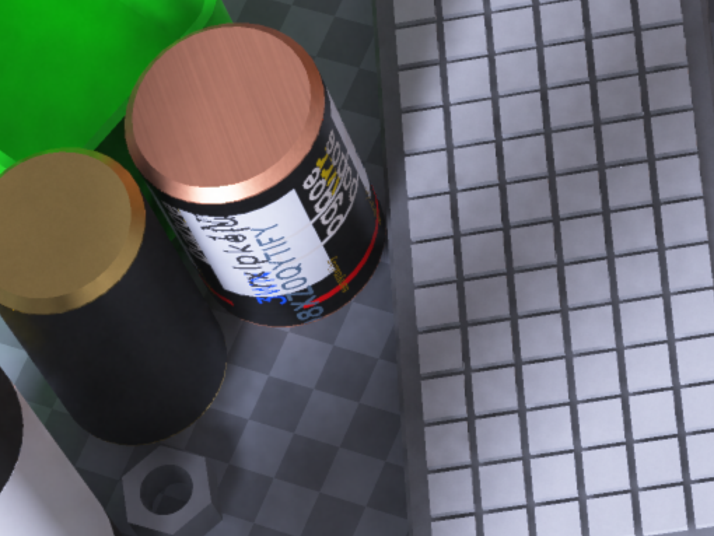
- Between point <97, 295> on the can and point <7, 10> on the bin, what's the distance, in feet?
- around 0.8 feet
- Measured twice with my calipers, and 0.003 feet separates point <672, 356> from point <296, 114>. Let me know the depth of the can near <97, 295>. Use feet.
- around 4.2 feet
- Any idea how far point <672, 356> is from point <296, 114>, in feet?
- That 0.003 feet doesn't fit this picture. I'd estimate 0.5 feet.
